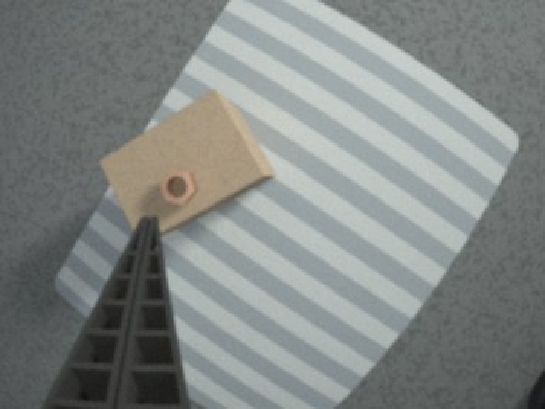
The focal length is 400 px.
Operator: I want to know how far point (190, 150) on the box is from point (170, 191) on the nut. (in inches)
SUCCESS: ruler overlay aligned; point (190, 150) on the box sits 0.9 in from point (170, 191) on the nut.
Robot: 0.9
